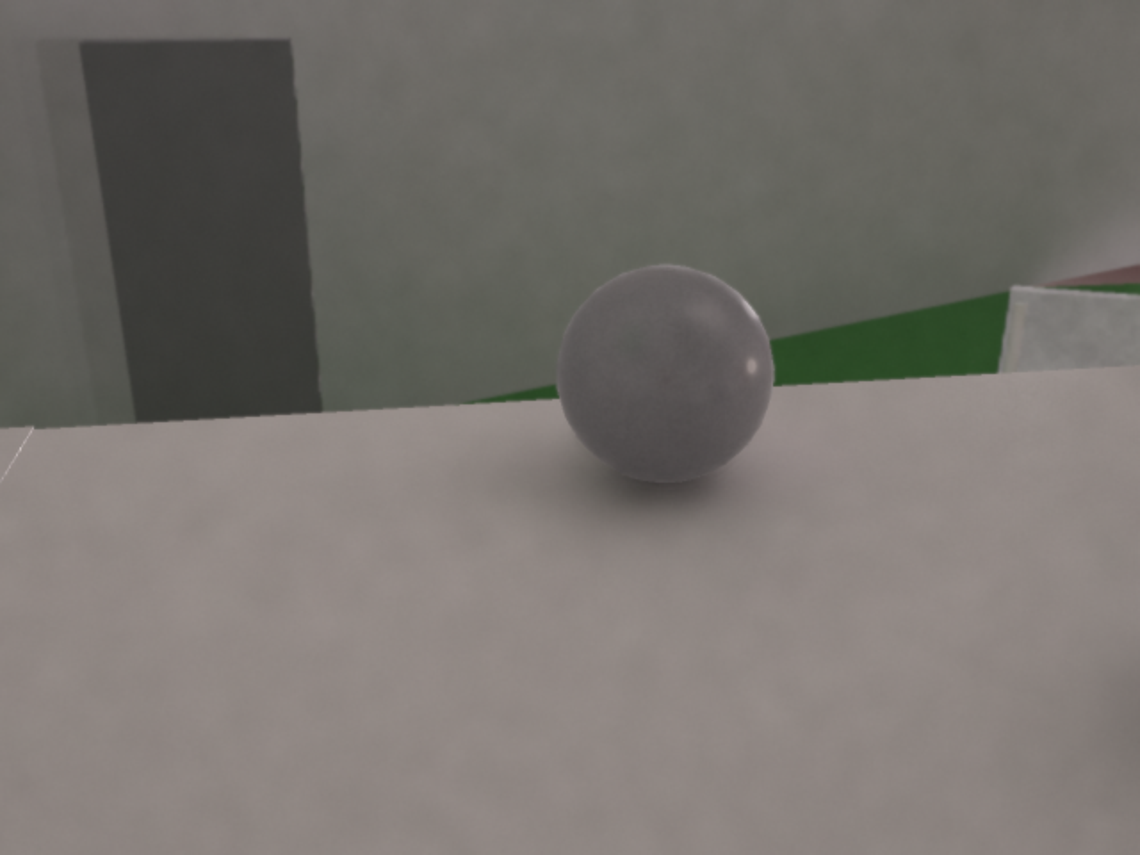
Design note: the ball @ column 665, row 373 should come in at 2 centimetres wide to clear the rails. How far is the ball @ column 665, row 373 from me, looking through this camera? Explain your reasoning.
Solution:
Physical size ≈ 4.1 cm
Endpoints: (558, 374), (773, 374)
Size in the image = 773 − 558 = 215 px
Focal length ≈ 1210 px
Distance from the camera = focal length × physical size ÷ size in the image = 1210 × 4.1 ÷ 215 = 23.1 cm
